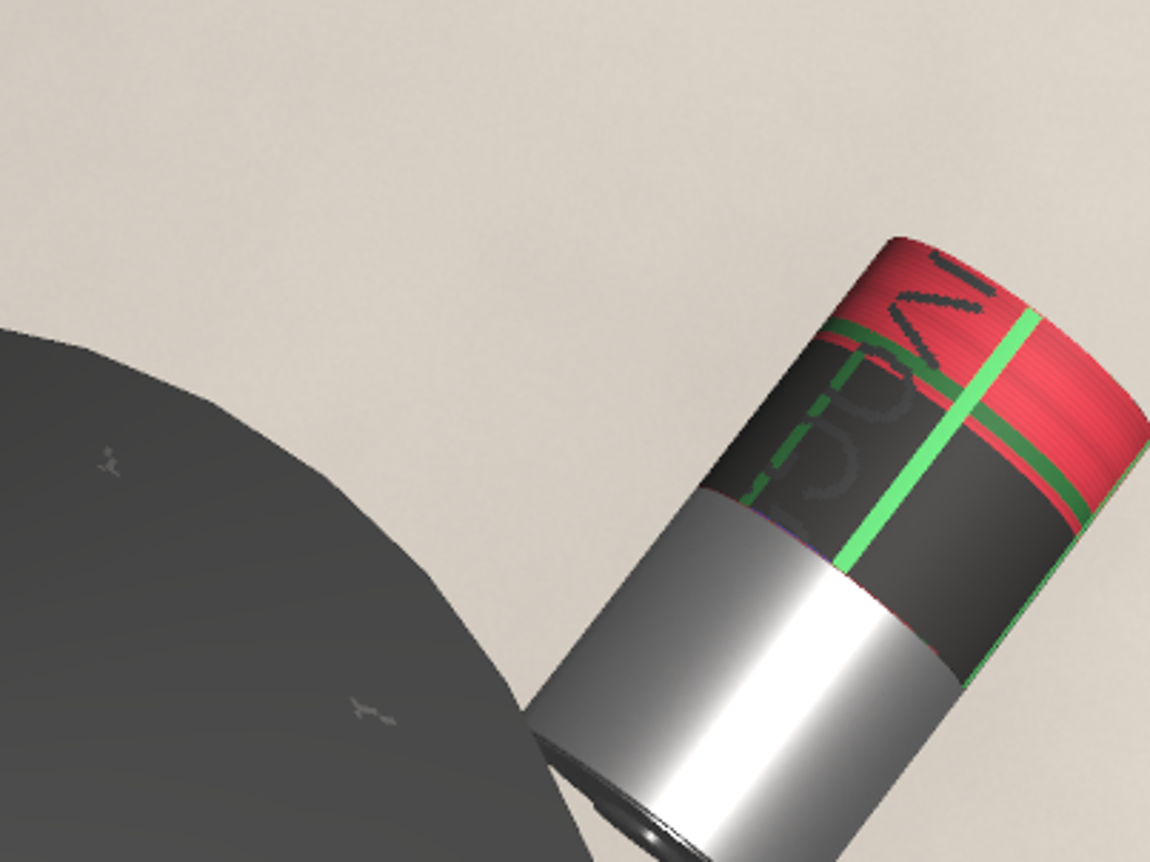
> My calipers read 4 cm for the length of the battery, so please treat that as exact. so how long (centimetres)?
4 cm.
